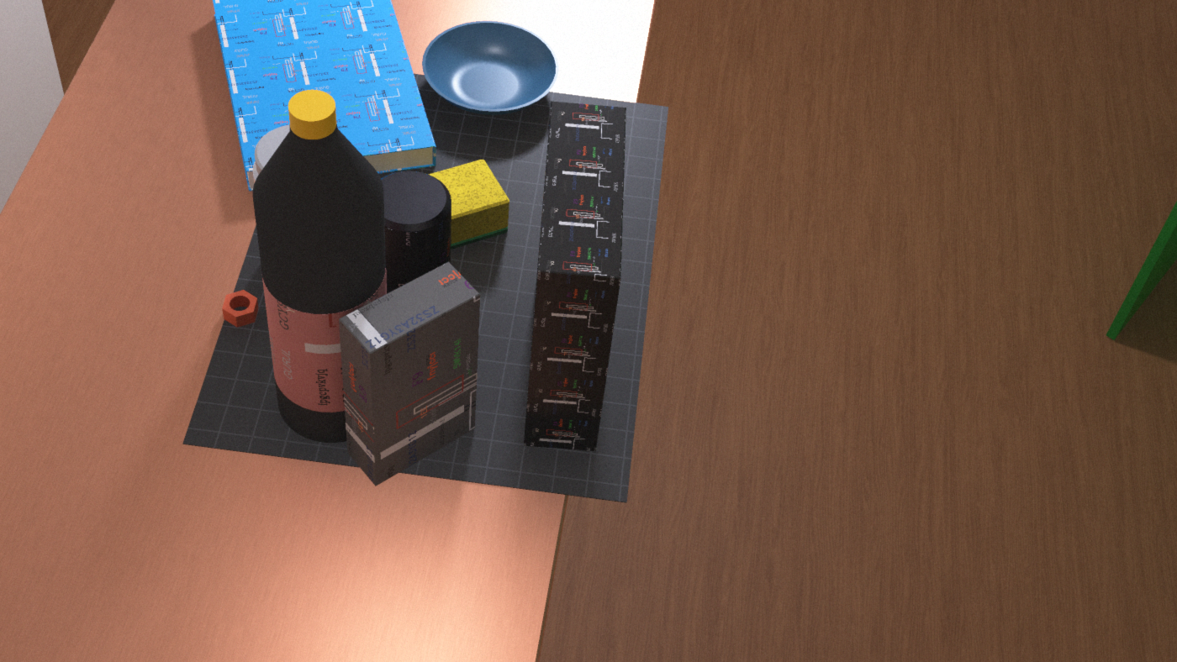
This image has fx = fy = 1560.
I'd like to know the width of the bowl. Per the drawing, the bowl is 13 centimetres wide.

13 centimetres

